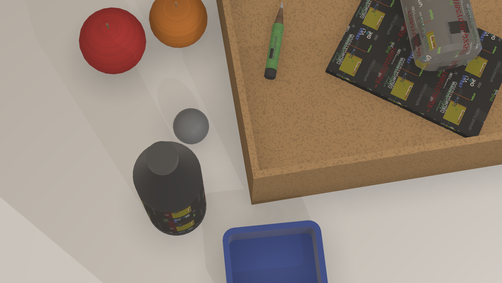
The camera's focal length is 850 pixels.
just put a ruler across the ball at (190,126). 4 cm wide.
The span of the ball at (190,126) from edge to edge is 4 cm.
